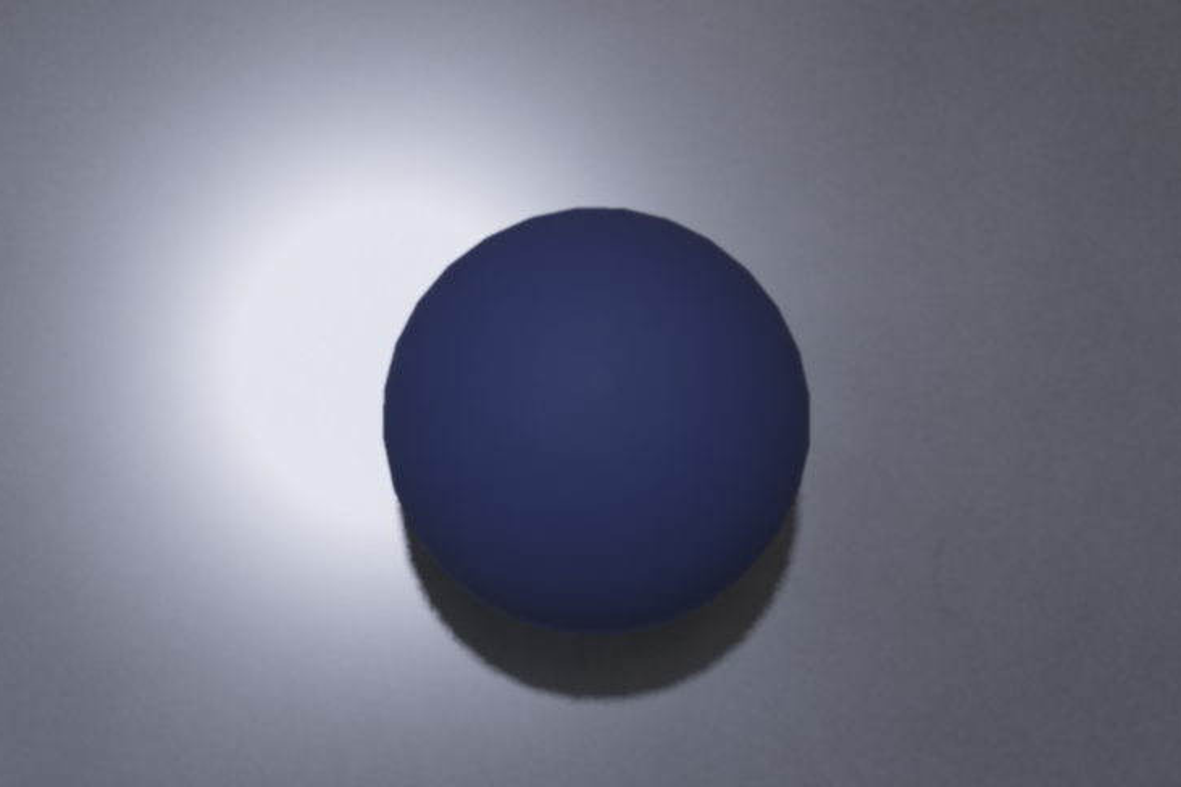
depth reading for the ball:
24 cm
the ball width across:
3.8 cm
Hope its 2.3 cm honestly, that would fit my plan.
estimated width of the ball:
3.8 cm
